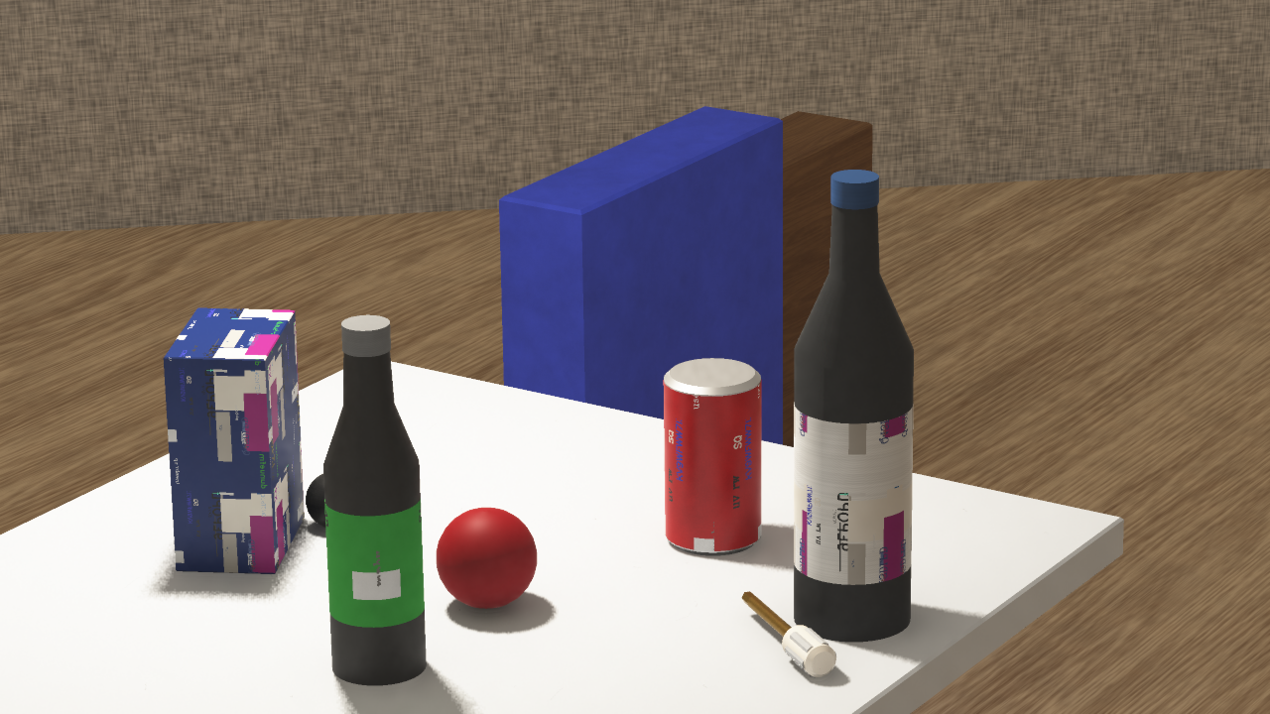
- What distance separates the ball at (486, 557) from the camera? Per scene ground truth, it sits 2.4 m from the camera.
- 2.4 m.
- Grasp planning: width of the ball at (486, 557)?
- Approximately 0.06 m.
